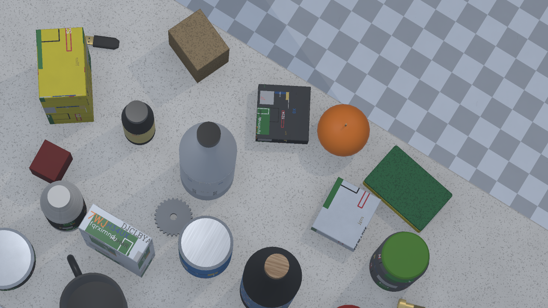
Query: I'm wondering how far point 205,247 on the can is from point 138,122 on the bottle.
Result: 0.19 metres or so.
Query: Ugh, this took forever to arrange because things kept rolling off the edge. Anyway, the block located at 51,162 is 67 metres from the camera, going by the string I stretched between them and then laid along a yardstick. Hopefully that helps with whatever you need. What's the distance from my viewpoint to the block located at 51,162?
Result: About 2.35 metres, going by the photo. Is 67 metres a typo?
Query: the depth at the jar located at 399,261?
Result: I'd estimate 2.25 metres.
